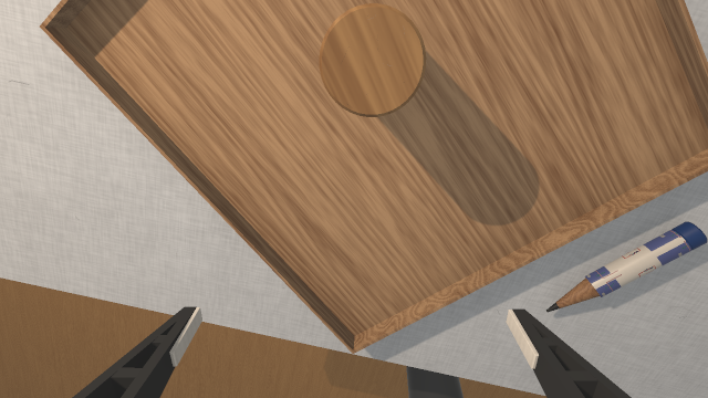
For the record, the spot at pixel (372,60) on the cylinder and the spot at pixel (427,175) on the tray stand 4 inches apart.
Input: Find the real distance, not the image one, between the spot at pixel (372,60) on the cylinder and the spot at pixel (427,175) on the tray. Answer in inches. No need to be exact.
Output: 4 inches
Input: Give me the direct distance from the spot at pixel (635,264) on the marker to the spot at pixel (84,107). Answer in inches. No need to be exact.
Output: 14 inches
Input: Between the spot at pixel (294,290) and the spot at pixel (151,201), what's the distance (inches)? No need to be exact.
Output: 5 inches
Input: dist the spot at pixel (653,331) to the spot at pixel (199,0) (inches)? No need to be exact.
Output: 15 inches
